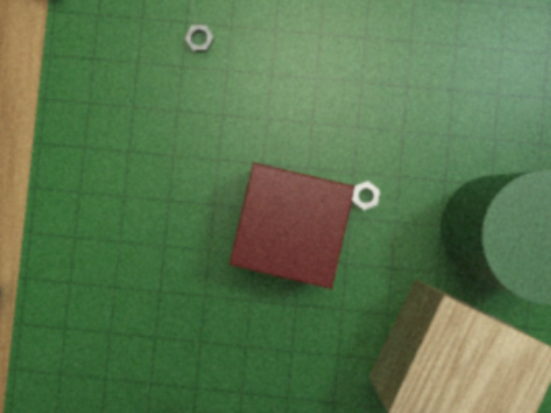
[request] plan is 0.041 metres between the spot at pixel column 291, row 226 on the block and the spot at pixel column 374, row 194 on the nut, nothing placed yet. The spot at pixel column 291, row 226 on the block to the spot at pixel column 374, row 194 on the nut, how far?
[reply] 0.046 metres
